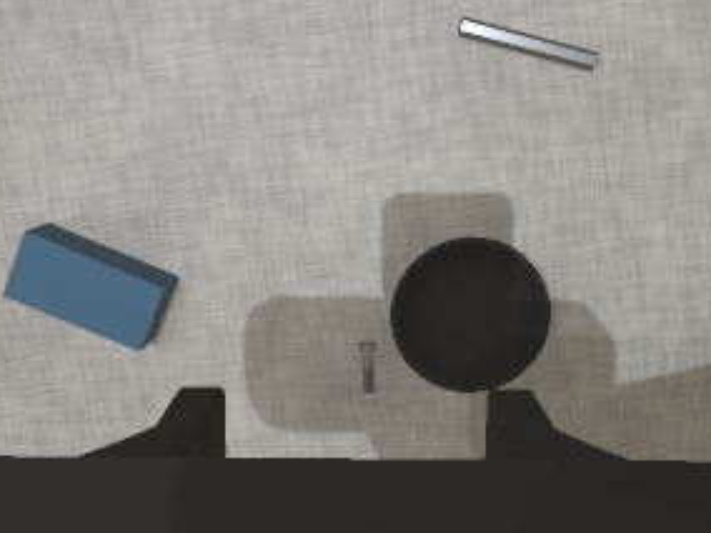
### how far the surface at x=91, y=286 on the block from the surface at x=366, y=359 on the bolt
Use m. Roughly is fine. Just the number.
0.15

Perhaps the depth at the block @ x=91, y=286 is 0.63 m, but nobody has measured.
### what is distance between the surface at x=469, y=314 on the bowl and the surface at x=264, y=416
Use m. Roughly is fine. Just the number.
0.13

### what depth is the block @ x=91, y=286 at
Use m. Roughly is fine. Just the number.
0.42

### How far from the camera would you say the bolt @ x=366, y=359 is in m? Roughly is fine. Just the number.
0.44

